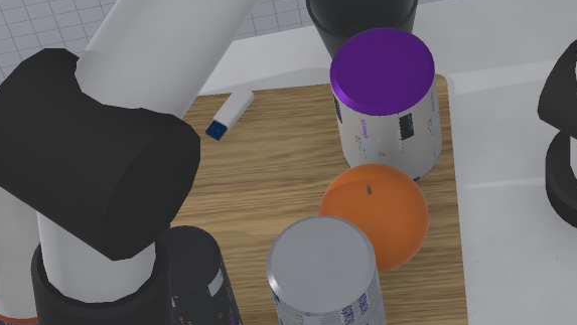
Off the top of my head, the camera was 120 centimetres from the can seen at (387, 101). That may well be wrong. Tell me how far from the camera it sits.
about 142.5 centimetres
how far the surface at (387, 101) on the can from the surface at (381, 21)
about 17.6 centimetres
